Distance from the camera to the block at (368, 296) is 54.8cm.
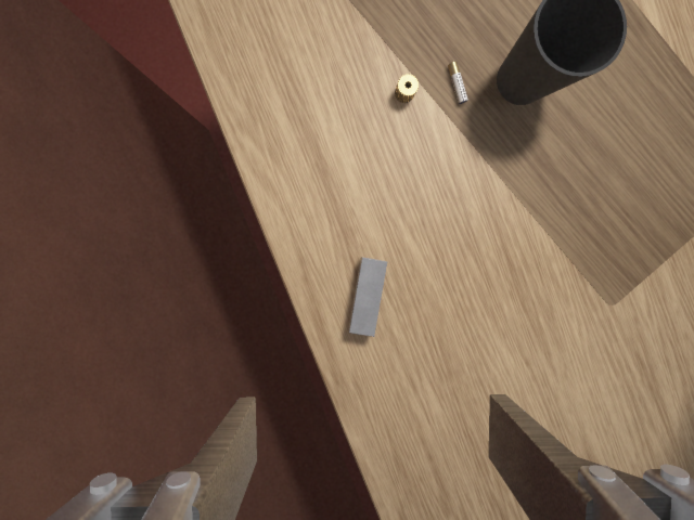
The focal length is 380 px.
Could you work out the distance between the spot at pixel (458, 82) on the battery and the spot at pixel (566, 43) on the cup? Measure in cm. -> 14.3 cm
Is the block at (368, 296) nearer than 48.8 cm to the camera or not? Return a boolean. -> false
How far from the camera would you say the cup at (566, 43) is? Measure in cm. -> 51 cm
